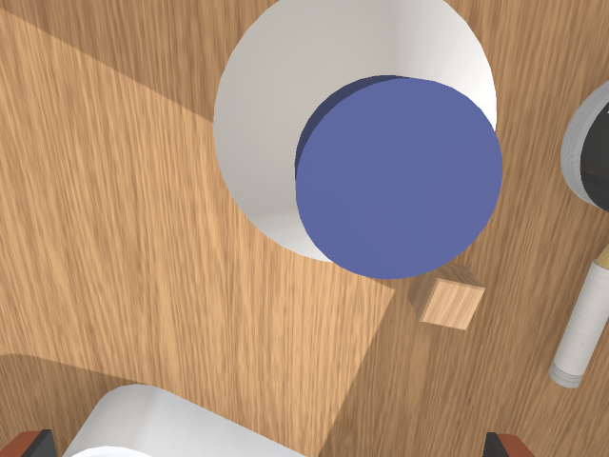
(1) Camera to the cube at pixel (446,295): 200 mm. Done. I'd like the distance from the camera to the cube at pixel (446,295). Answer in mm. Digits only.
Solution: 200
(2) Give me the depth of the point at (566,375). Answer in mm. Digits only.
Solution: 236
